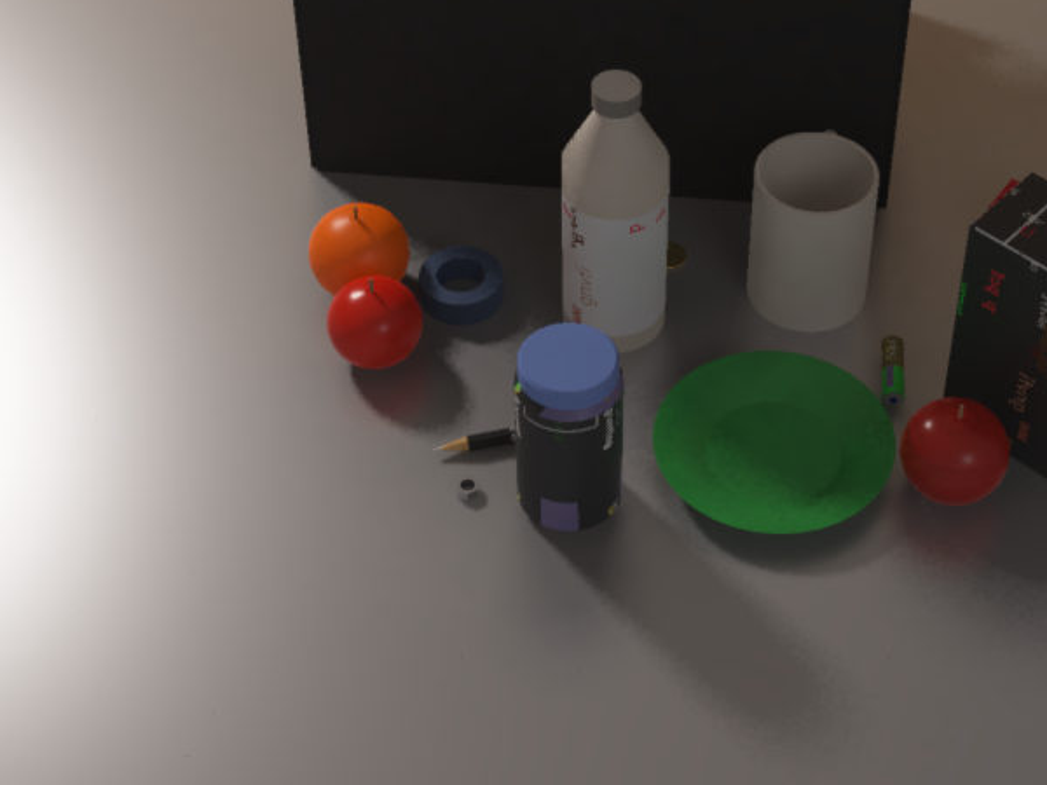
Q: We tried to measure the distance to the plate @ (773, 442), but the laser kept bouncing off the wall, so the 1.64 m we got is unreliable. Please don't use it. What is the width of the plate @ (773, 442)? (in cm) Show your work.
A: Distance ≈ 142.6 cm
Edges: (653, 442), (894, 442)
Apparent size = 894 - 653 = 241 px
Focal length ≈ 2330 px
Actual size = distance · apparent size / focal length = 142.6 · 241 / 2330 = 14.7 cm
